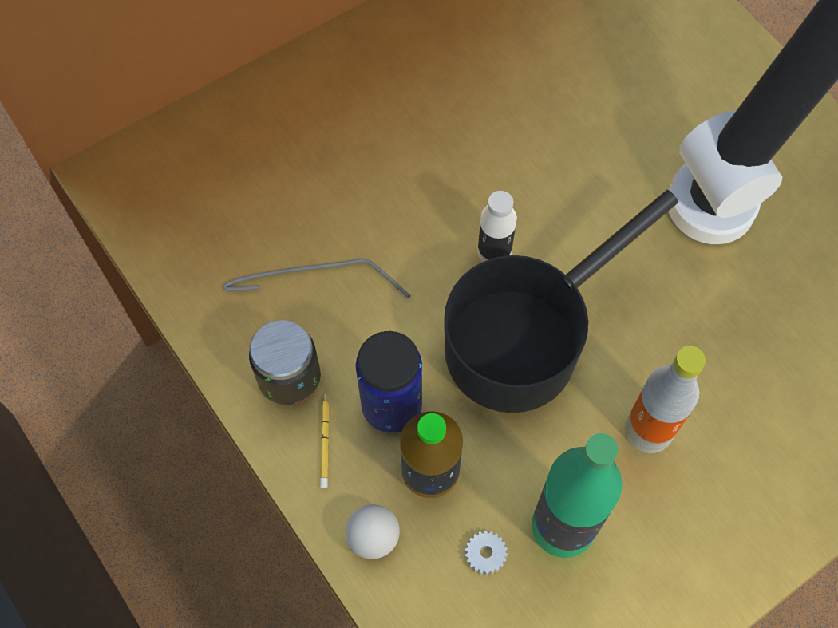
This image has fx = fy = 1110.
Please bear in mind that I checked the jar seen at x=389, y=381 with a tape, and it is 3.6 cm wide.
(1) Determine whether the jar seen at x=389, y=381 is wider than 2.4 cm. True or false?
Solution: true
